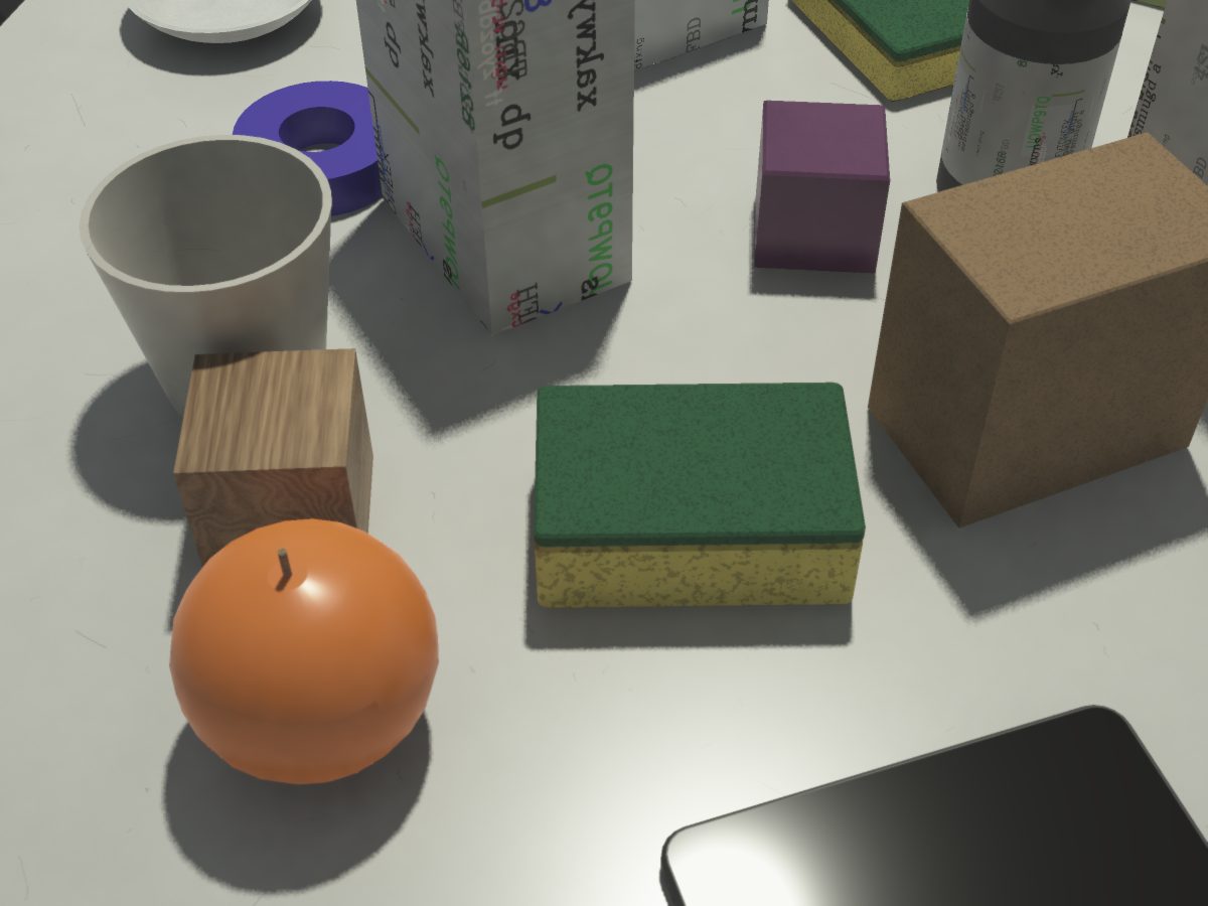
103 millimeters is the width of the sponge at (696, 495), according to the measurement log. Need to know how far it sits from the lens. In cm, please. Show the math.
Actual span ≈ 10.3 cm (your figure)
Opposite edges: (534, 496), (859, 492)
Span in the image = √((859 - 534)² + (496 - 492)²) = 325 px
Focal length ≈ 1580 px
Distance from the camera = focal length · actual span / span in the image = 1580 · 10.3 / 325 = 50.1 cm
